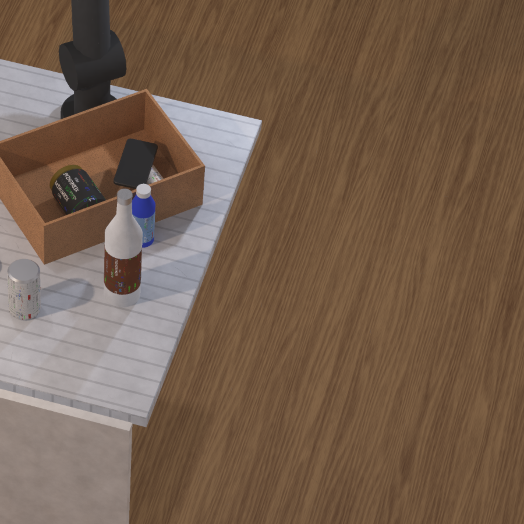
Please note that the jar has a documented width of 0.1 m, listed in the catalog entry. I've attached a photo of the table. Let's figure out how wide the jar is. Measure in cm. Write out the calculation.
True size = 10.0 cm (from the question)
No estimate is needed, so the answer is 10.0 cm.
